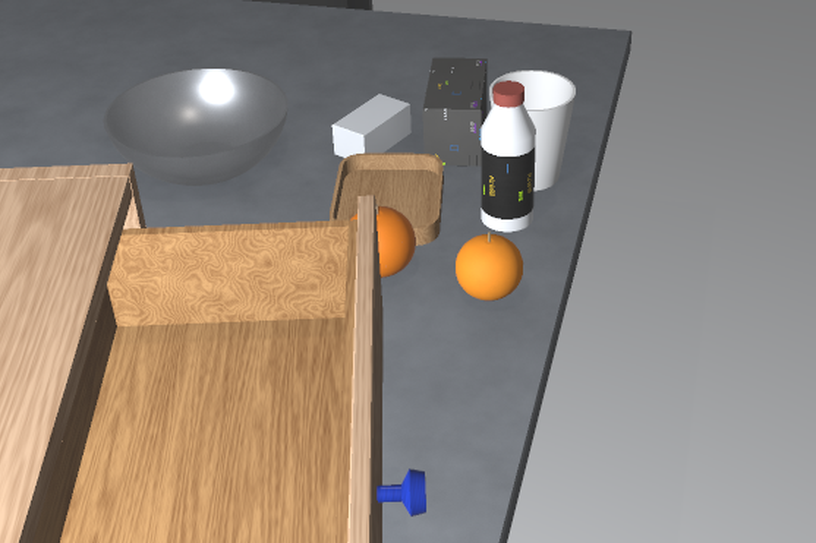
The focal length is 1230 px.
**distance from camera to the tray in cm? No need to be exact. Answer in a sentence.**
The range from the camera to the tray is 132 centimeters.

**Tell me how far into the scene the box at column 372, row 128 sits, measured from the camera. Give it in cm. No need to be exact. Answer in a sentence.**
The box at column 372, row 128 is at a depth of 135 centimeters.

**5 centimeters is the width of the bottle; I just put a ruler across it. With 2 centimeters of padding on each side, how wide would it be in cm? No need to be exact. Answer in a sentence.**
That would be 9 centimeters.

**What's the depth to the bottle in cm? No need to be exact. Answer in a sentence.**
The distance from the camera to the bottle is 116 centimeters.

